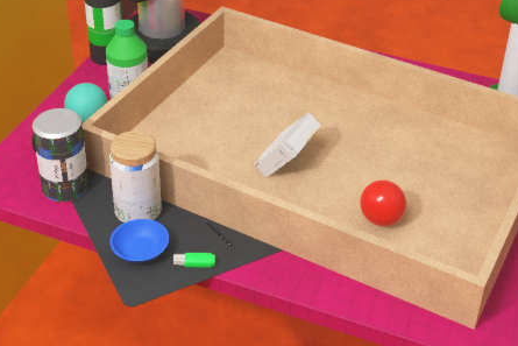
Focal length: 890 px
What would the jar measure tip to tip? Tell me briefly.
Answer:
around 120 mm
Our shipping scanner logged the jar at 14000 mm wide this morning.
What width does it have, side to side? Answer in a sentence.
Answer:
Roughly 61 mm. The 14000 mm figure must have the wrong number or unit.
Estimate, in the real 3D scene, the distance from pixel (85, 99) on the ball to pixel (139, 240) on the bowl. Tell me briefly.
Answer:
271 mm
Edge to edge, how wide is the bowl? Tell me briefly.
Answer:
75 mm
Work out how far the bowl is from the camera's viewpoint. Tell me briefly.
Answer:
Maybe 1188 mm.
